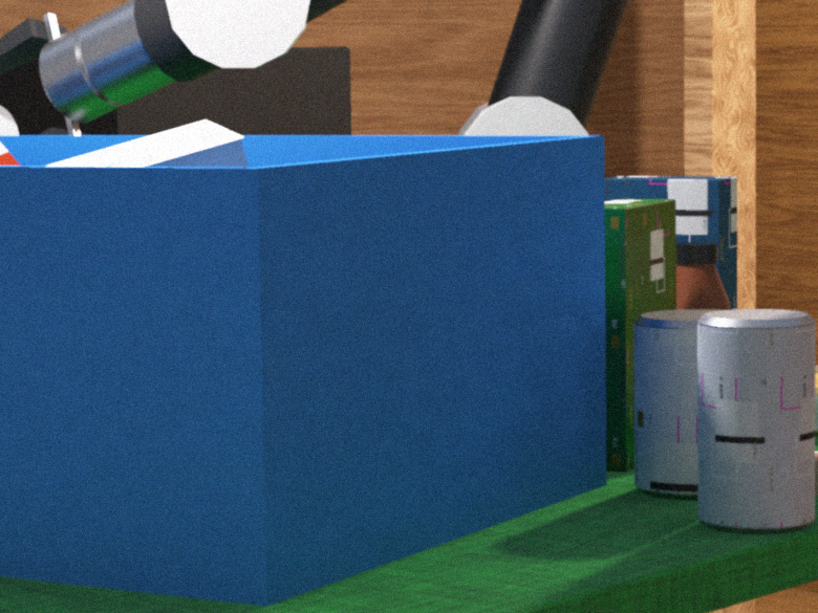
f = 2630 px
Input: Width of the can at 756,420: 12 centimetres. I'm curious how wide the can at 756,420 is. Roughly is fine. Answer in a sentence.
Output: The can at 756,420 measures 12 centimetres across.
